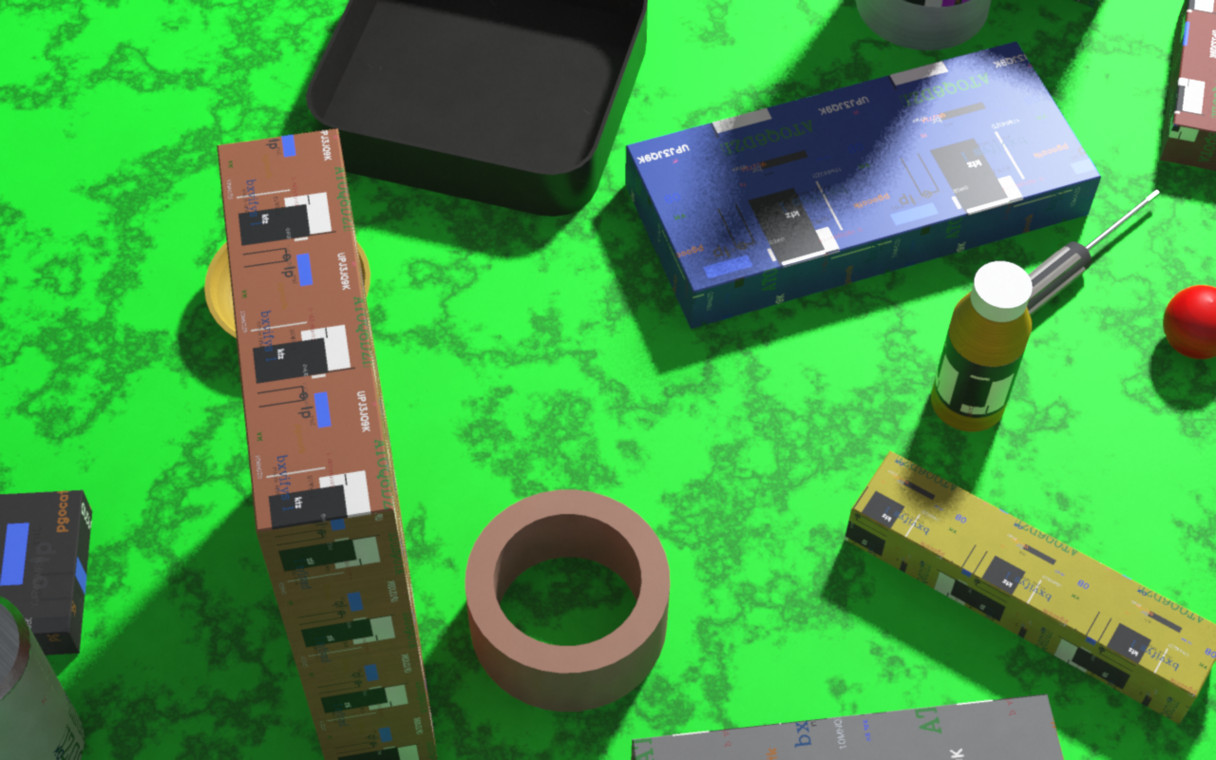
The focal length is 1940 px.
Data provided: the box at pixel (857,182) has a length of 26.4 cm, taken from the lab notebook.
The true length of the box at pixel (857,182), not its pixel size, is 26.4 cm.
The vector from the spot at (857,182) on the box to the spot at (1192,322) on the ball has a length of 20.8 cm.
